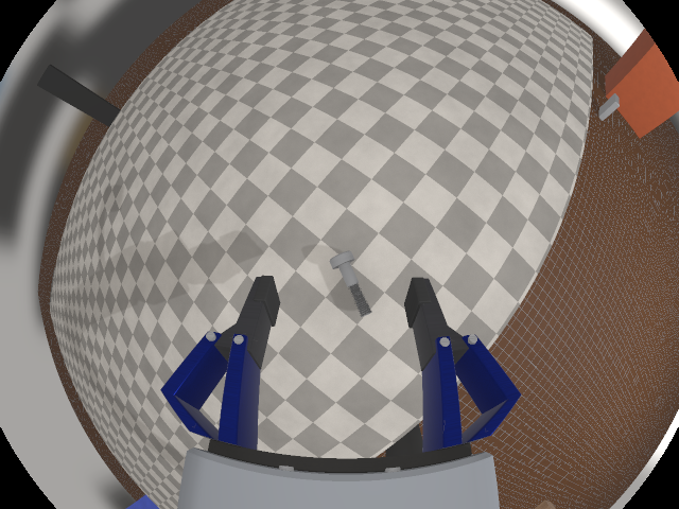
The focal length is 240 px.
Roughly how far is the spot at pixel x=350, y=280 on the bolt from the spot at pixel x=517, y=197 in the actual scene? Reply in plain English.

Around 210 mm.

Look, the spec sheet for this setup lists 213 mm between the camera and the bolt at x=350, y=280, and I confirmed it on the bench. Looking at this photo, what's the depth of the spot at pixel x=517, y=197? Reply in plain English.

That's 208 mm.

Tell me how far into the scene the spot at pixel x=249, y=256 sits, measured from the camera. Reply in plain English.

The camera is 251 mm from the spot at pixel x=249, y=256.

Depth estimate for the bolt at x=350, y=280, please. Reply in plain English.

213 mm from the camera.

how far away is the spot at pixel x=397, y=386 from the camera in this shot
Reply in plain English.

211 mm from the camera.

